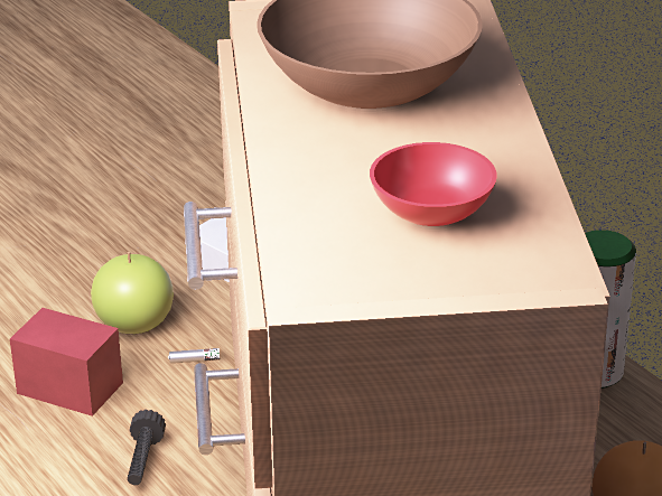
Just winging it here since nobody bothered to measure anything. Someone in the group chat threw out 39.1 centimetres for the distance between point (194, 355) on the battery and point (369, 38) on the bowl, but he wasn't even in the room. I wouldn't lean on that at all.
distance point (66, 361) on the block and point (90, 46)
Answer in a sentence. The straight-line distance between point (66, 361) on the block and point (90, 46) is 69.6 centimetres.
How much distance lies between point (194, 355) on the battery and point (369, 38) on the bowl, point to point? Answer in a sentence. The Euclidean distance from point (194, 355) on the battery to point (369, 38) on the bowl measures 35.9 centimetres.
